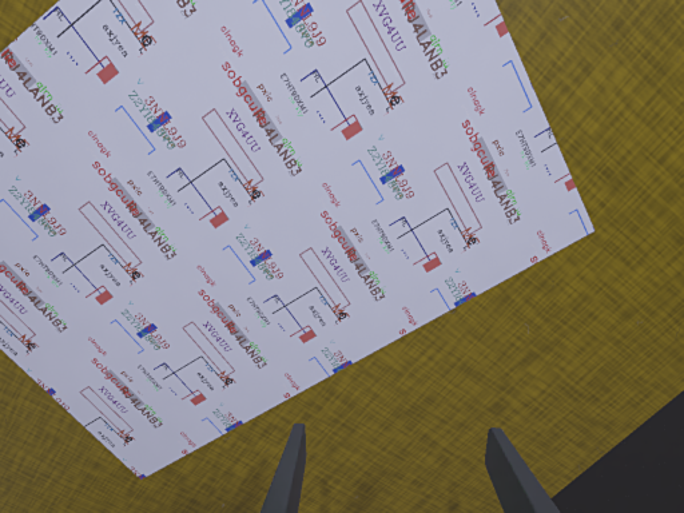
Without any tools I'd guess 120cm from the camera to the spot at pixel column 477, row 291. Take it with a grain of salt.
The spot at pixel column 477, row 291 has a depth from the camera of 19cm.
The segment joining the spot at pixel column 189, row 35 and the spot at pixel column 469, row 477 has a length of 28cm.
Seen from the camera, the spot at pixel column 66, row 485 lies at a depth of 23cm.
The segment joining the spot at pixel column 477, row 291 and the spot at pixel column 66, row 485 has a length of 28cm.
